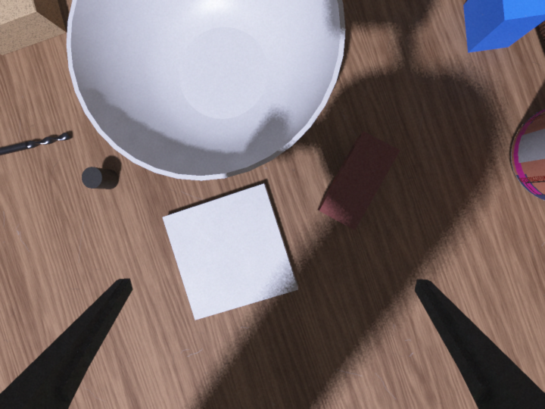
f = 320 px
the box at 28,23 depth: 10.3 inches
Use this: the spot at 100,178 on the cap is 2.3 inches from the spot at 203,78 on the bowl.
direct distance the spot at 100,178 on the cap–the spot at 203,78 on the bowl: 2.3 inches
